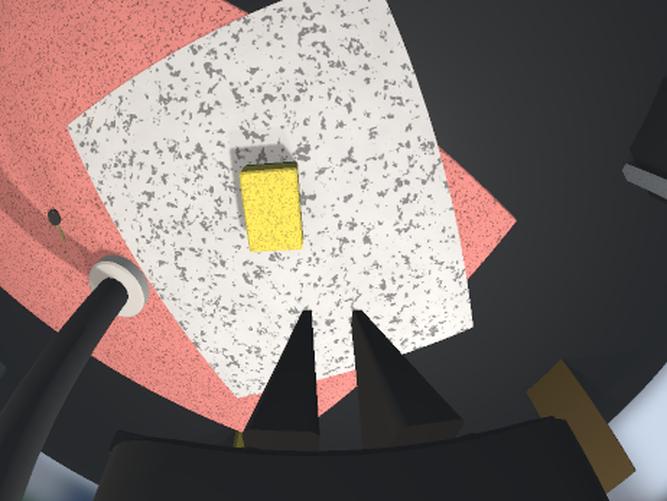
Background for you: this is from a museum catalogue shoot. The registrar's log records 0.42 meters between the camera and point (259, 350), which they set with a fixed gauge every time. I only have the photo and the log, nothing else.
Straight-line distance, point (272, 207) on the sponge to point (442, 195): 0.18 meters.
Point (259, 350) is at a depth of 0.42 meters.
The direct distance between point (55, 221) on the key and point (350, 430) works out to 1.843 meters.
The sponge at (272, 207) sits 0.298 meters from the camera.
